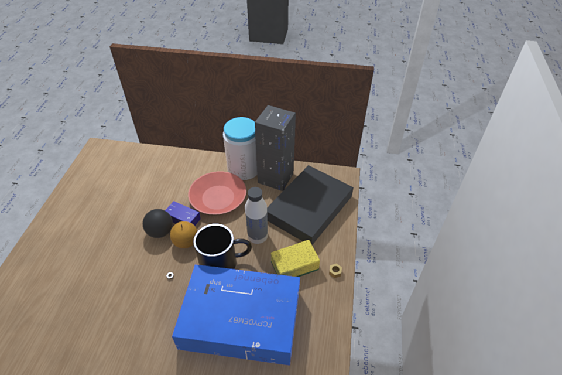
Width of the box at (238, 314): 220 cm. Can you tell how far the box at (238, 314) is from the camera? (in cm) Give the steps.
220 cm can't be right, so I'll go by the picture.
Physical size ≈ 21.6 cm
Edges: (181, 307), (295, 321)
Apparent size = √((295 - 181)² + (321 - 307)²) = 115 px
Focal length ≈ 430 px
Distance from the camera = focal length × physical size / apparent size = 430 × 21.6 / 115 = 80.8 cm
